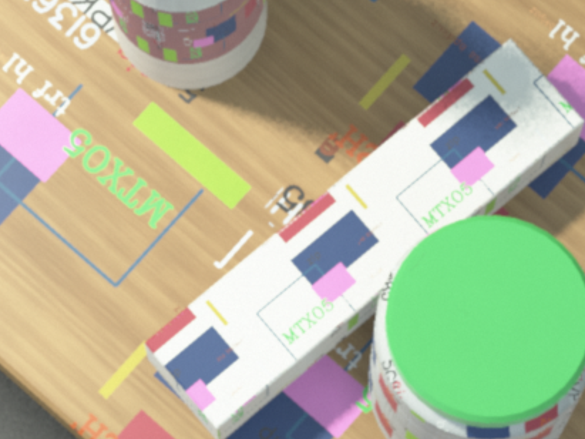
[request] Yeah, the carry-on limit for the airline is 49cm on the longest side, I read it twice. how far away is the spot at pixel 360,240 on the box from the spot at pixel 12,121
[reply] 15cm
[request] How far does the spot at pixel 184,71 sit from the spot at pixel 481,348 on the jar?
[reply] 20cm
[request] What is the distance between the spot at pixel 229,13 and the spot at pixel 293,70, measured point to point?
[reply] 10cm
